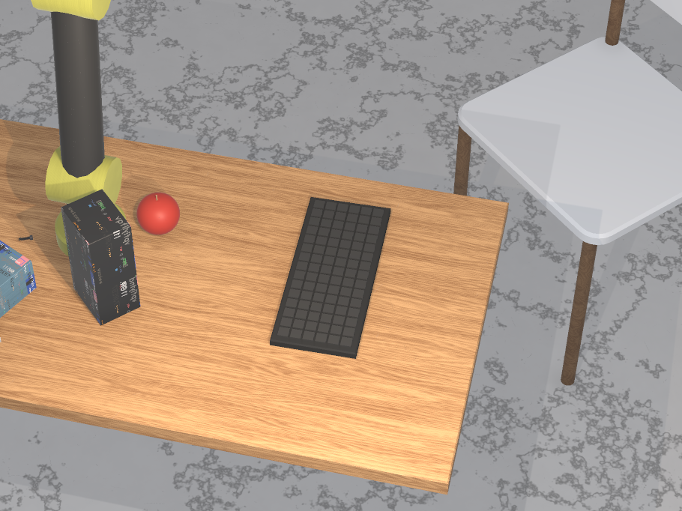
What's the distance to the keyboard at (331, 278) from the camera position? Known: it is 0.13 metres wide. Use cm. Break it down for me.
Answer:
Physical size = 13.0 cm, as given
Edge pixels: (291, 267), (372, 287)
Size in the image = √((372 − 291)² + (287 − 267)²) = 83 px
Focal length ≈ 1720 px
Distance from the camera = focal length × physical size ÷ size in the image = 1720 × 13.0 ÷ 83 = 269.4 cm
